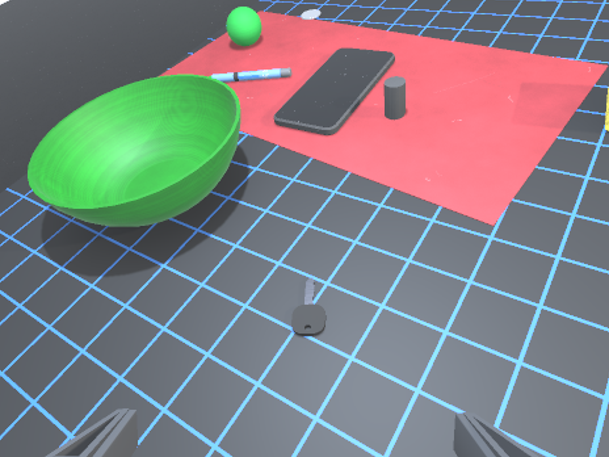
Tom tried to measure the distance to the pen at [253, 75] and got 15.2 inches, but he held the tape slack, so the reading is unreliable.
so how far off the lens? 19.1 inches
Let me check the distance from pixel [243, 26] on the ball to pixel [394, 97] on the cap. 9.5 inches
